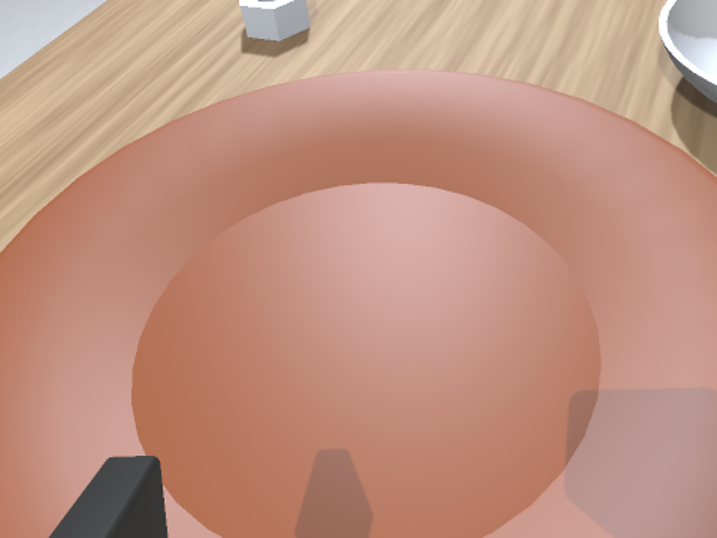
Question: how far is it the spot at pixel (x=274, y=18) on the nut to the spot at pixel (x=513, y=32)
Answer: 11.5 cm

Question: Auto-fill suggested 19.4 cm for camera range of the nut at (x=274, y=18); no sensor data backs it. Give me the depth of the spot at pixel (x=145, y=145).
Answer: 26.1 cm

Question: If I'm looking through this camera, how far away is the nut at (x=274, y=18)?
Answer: 33.4 cm

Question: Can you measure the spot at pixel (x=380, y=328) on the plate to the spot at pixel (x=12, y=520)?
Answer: 10.8 cm

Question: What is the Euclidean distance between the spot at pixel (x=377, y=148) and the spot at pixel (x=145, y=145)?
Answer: 8.7 cm

